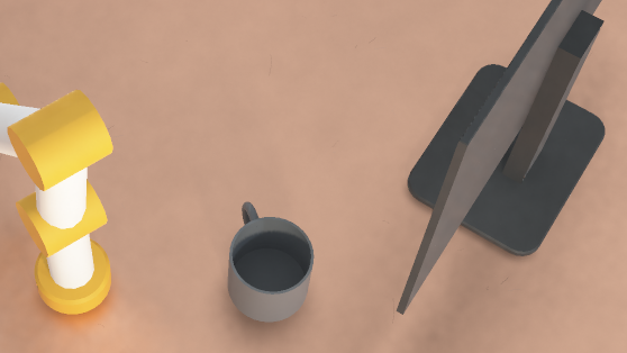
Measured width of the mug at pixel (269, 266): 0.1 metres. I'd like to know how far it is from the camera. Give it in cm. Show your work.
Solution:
Real span ≈ 10.0 cm, as given
Endpoints: (229, 255), (310, 275)
Span in the image = √((310 − 229)² + (275 − 255)²) = 83 px
Focal length ≈ 1300 px
Distance = focal length × real span ÷ span in the image = 1300 × 10.0 ÷ 83 = 156.6 cm
